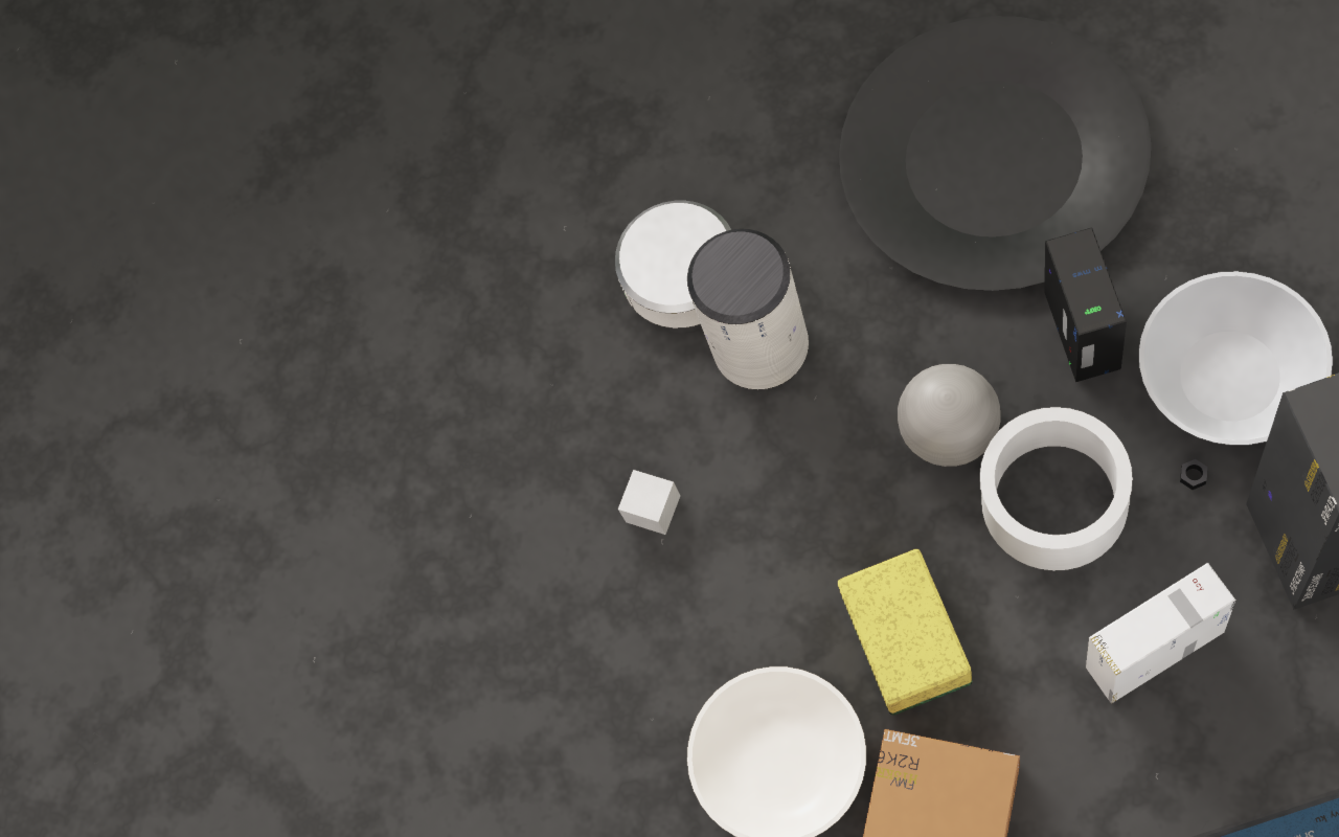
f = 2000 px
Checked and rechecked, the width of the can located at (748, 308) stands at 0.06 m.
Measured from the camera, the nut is 1.19 m away.
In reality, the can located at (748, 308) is 0.06 m wide.
